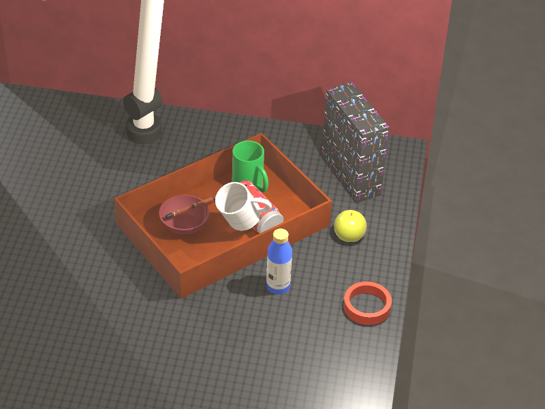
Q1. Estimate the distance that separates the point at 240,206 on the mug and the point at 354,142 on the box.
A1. 1 foot

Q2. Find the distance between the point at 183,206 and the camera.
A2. 10 feet

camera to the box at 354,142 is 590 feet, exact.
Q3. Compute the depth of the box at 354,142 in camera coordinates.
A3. I think there's been a mix-up: it looks like 10 feet, not 590 feet.

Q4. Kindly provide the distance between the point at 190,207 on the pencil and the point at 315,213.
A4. 1 foot

